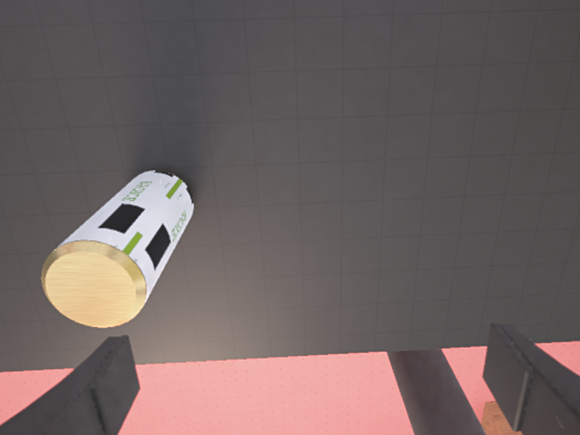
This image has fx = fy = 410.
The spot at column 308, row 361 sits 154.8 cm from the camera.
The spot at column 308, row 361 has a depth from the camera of 154.8 cm.
